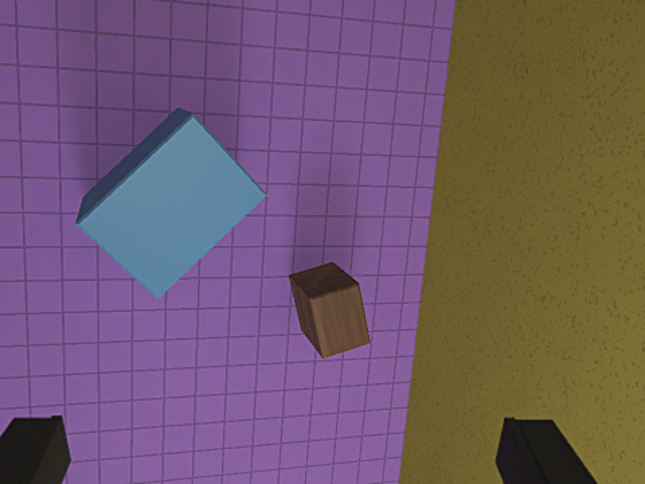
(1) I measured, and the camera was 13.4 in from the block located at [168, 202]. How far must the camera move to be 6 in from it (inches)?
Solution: That comes to 7.4 in.
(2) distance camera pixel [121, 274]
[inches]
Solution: The depth is 17 in.
